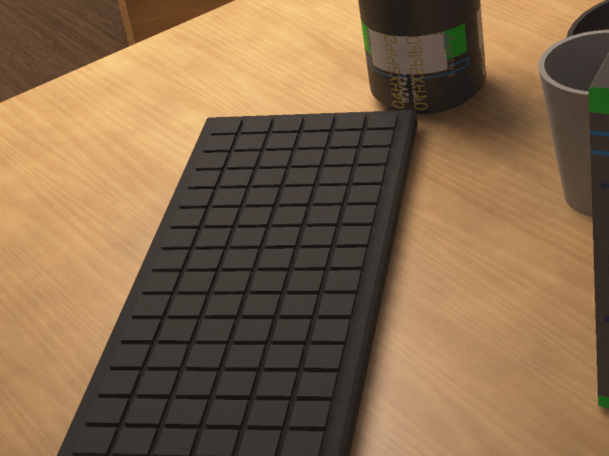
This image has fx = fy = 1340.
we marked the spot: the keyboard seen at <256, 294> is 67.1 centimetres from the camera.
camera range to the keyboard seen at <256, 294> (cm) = 67.1
